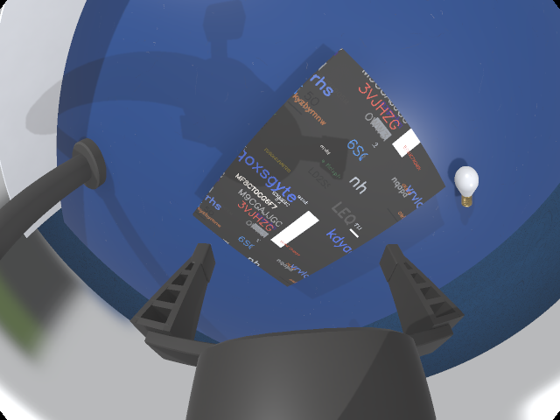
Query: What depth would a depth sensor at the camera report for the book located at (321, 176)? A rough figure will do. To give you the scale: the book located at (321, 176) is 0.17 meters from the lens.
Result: 0.17 meters
